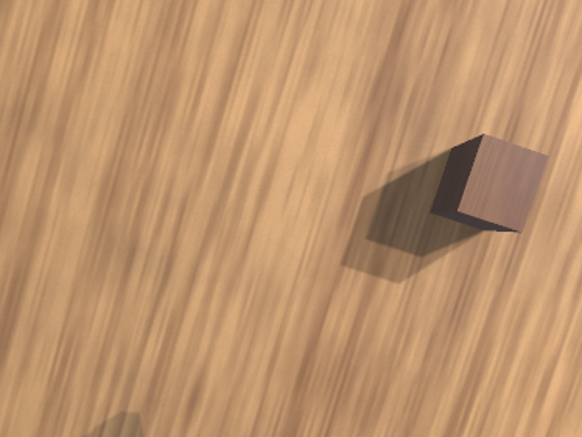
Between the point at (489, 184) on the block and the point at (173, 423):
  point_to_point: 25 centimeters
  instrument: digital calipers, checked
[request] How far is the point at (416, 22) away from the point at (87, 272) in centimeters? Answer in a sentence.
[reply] The 3D distance between the point at (416, 22) and the point at (87, 272) comes to 26 centimeters.
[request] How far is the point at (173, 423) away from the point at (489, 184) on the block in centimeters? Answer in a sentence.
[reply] The distance from the point at (489, 184) on the block to the point at (173, 423) is 25 centimeters.
